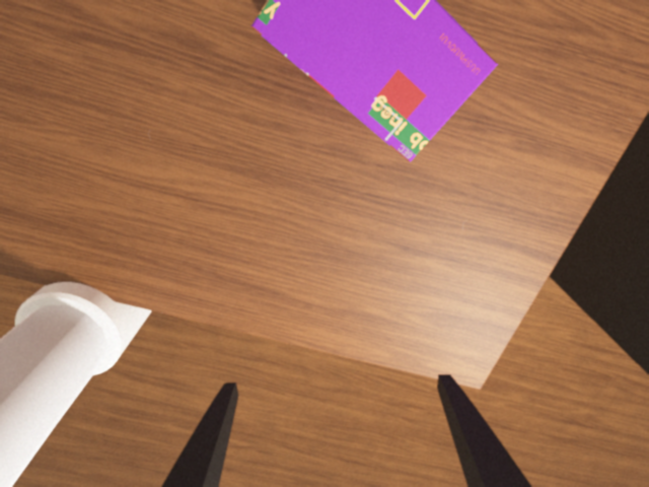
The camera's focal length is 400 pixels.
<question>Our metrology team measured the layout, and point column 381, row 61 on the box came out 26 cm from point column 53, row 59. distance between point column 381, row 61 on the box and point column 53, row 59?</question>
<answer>26 cm</answer>
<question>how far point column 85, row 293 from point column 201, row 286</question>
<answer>11 cm</answer>
